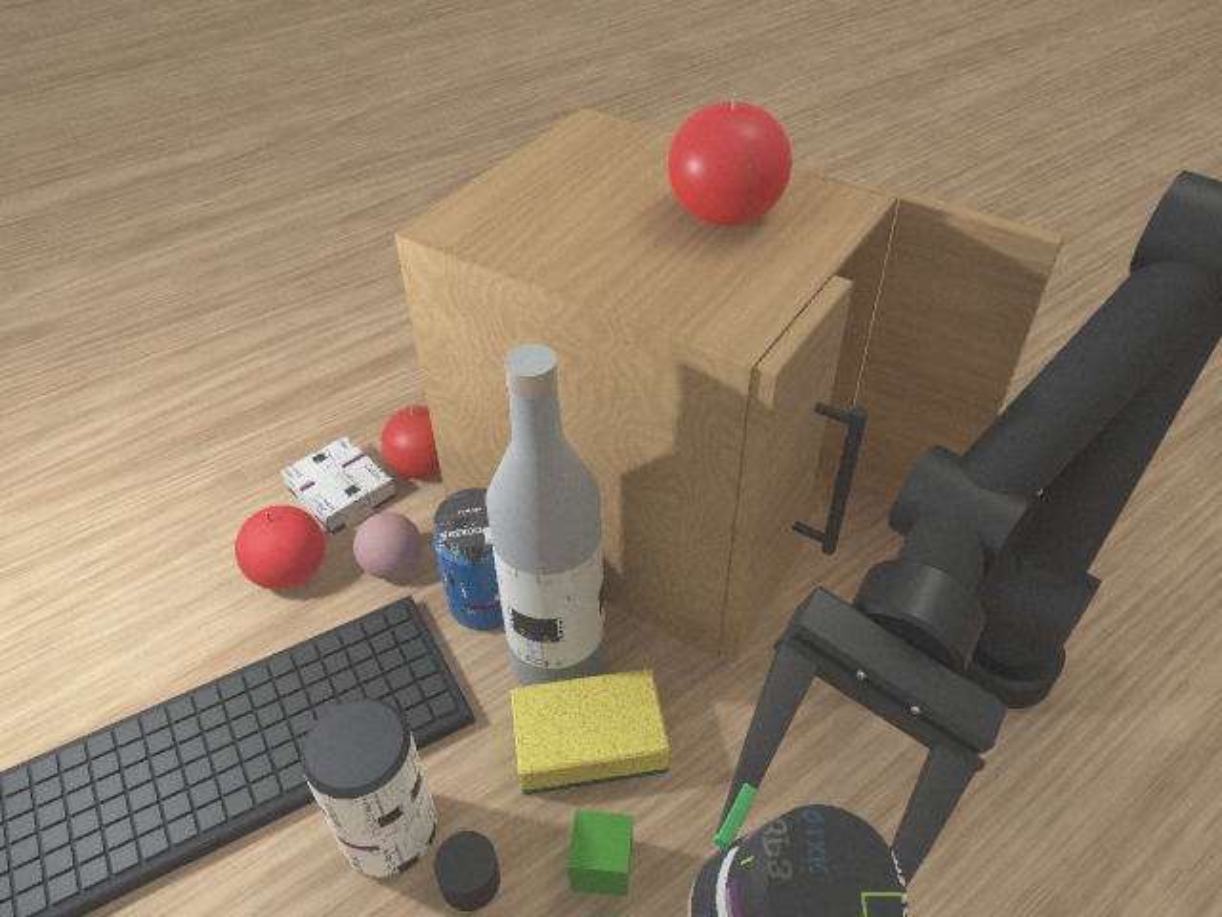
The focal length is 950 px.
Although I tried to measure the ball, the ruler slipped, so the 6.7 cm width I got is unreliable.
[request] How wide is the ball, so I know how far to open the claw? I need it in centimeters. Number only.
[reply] 5.4
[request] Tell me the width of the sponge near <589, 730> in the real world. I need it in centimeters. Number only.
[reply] 7.3
